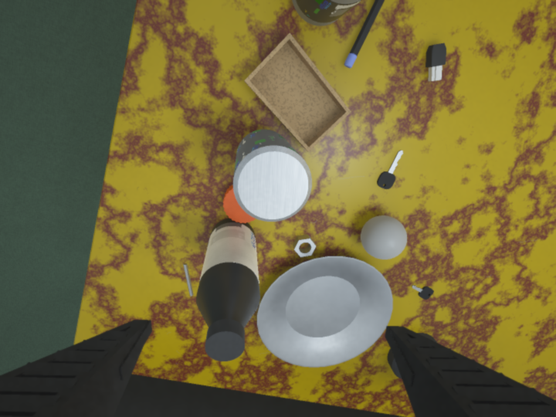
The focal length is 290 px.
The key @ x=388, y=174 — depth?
37.3 cm
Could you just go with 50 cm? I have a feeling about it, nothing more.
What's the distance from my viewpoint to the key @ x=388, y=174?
37.3 cm
